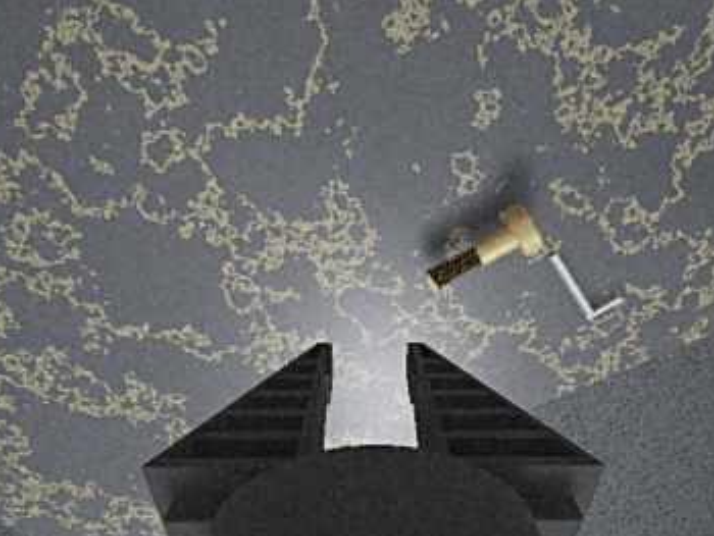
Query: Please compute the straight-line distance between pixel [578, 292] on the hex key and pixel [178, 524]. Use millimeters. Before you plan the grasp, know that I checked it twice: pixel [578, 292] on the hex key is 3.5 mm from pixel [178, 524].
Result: 3.5 mm can't be right. It looks like about 270 mm.
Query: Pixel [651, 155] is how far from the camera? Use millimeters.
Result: That's 247 mm.
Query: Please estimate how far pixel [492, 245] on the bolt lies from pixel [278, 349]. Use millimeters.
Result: Approximately 163 mm.
